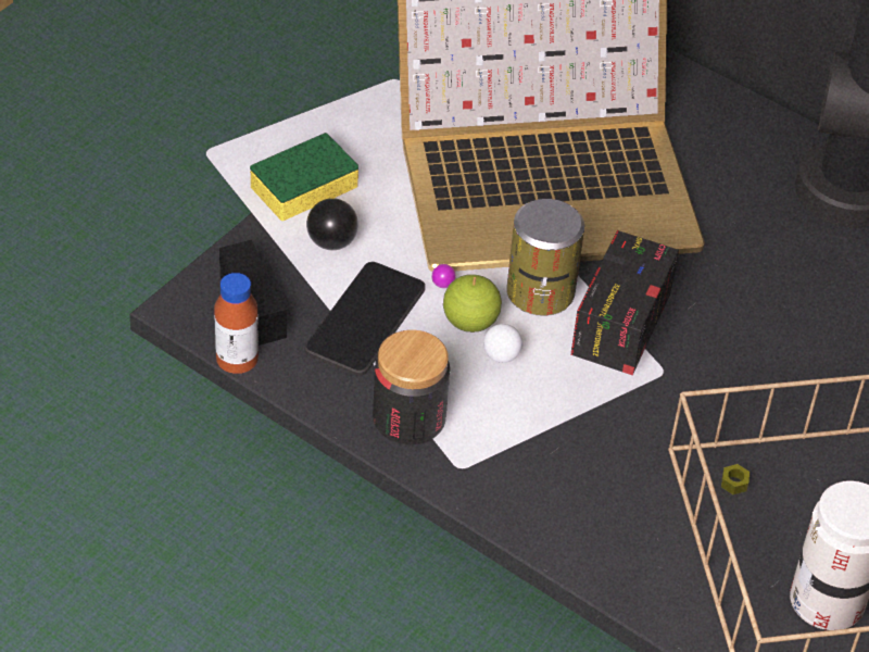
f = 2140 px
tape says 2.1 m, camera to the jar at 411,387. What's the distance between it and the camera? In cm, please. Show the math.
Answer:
Distance ≈ 210.0 cm (given)
Answer: 210.0 cm
